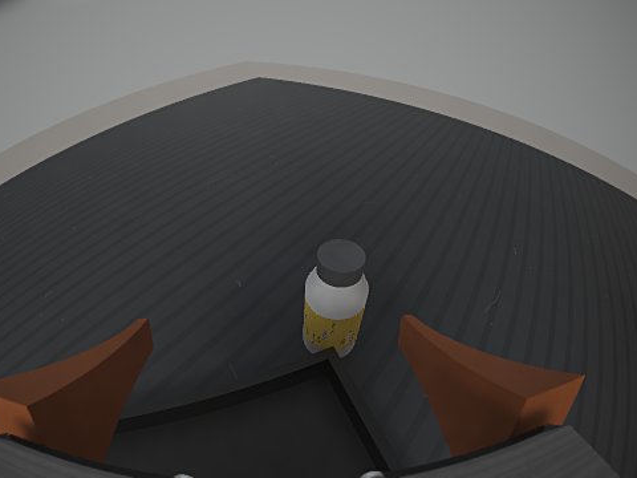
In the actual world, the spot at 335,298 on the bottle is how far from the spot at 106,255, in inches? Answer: 10.8 inches.
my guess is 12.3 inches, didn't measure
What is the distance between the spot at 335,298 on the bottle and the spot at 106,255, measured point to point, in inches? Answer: 10.8 inches.
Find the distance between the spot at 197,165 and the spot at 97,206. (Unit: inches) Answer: 6.7 inches.
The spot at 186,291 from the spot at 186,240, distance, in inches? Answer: 3 inches.
